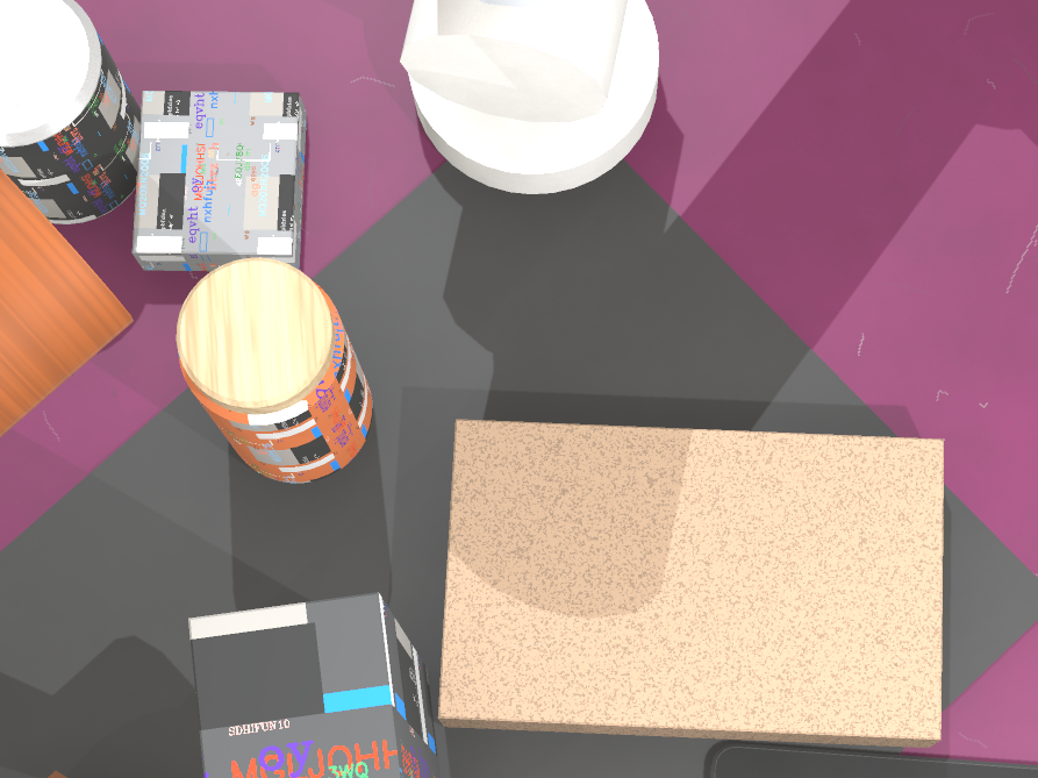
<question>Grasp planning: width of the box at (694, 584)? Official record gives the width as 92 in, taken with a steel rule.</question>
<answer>That 92 in doesn't fit this picture. I'd estimate 5.2 in.</answer>
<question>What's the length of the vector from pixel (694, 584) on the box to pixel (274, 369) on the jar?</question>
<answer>approximately 8.1 in</answer>
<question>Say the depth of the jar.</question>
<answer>approximately 34.4 in</answer>
